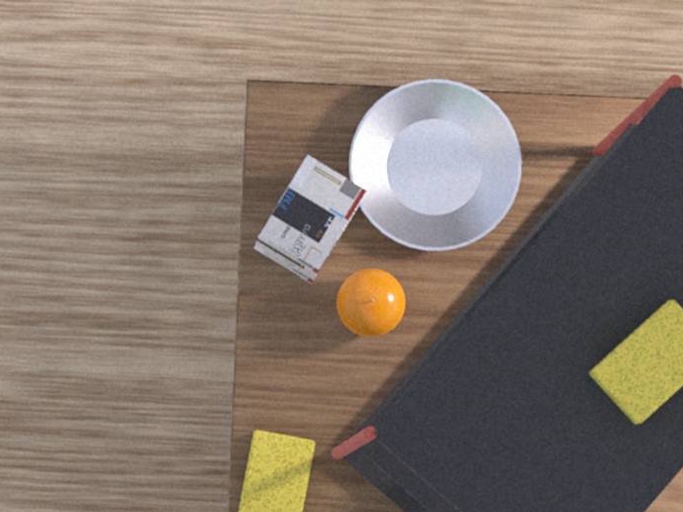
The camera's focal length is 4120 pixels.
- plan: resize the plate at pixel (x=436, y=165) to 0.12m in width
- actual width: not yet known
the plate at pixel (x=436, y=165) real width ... 0.16m
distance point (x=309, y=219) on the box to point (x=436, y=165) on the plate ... 0.22m
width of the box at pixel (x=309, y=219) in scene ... 0.06m
